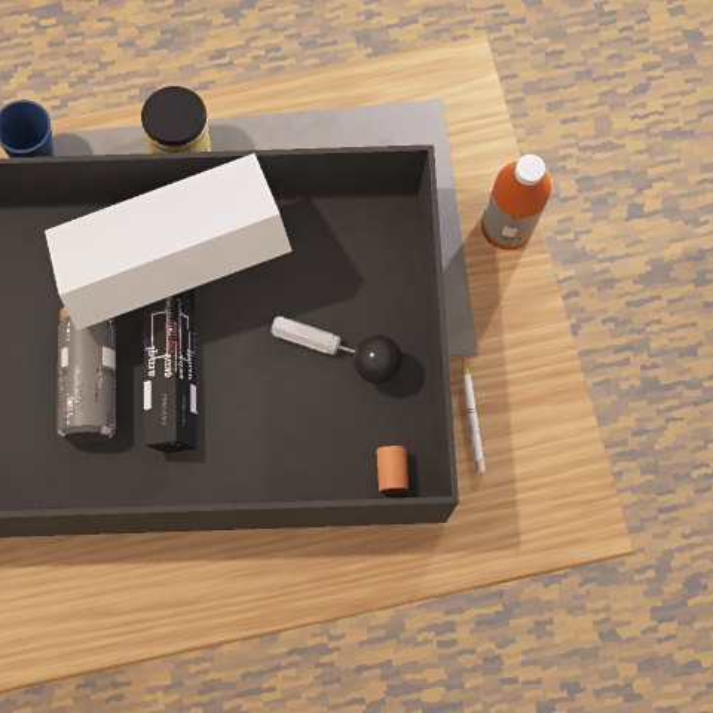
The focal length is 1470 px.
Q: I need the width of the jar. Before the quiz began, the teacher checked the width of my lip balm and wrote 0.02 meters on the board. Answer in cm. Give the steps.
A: Depth: about 161.1 cm
Endpoints: (58, 374), (115, 374)
Apparent size = 115 - 58 = 57 px
Physical size = depth * apparent size / focal length = 161.1 * 57 / 1470 = 6.2 cm
